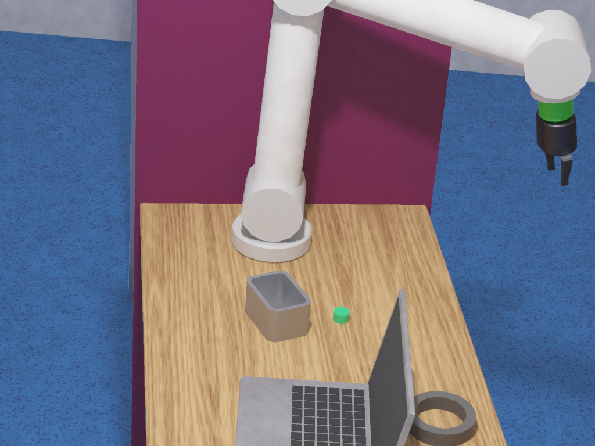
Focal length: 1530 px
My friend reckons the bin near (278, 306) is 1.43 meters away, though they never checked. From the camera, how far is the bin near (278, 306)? 2.57 meters
